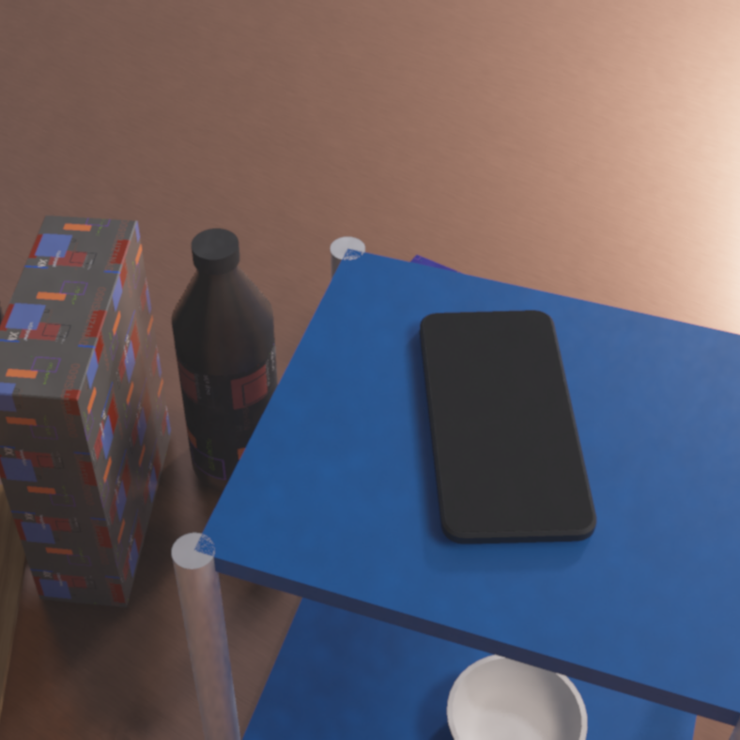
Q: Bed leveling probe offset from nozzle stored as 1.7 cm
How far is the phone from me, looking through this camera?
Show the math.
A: True size ≈ 7.2 cm
Endpoints: (431, 435), (575, 419)
Size in pixels = √((575 - 431)² + (435 - 419)²) = 145 px
Focal length ≈ 1240 px
Distance = focal length · true size / size in pixels = 1240 · 7.2 / 145 = 61.6 cm
